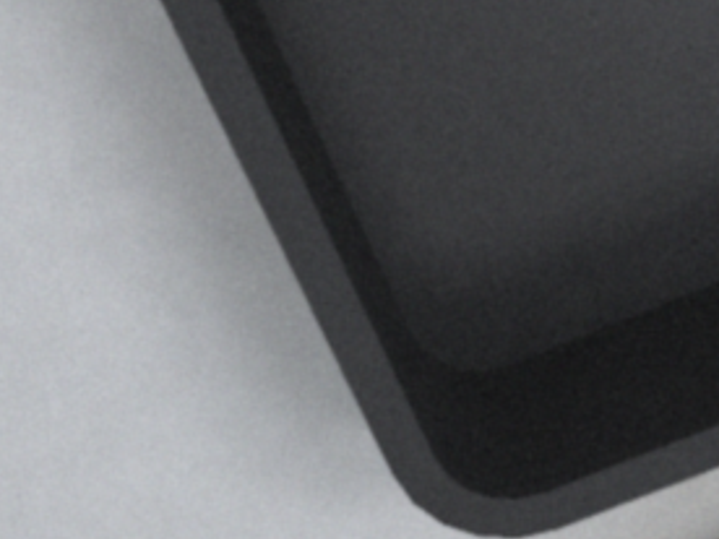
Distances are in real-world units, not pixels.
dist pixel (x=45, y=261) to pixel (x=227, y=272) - 3.4 cm
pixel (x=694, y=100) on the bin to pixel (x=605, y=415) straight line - 6 cm
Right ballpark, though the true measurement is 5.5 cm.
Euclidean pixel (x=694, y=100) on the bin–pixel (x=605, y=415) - 5.5 cm
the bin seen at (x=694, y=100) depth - 30.5 cm
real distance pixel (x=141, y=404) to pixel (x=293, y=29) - 7.5 cm
